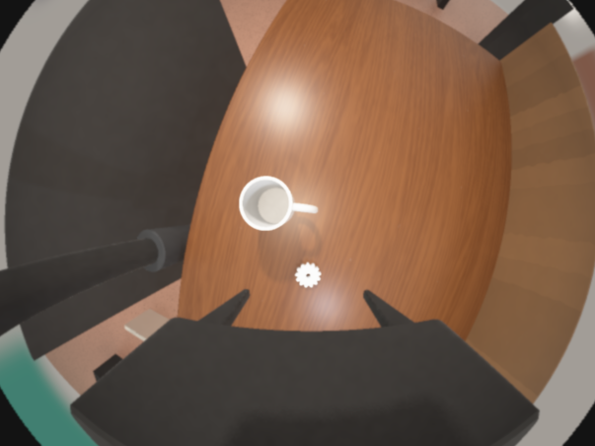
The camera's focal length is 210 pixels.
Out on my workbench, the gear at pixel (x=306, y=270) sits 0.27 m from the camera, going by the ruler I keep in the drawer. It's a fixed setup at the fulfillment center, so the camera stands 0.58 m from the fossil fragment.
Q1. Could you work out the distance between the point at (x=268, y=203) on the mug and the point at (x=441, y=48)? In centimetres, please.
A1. 44.8

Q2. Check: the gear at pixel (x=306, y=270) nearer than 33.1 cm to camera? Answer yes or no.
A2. yes

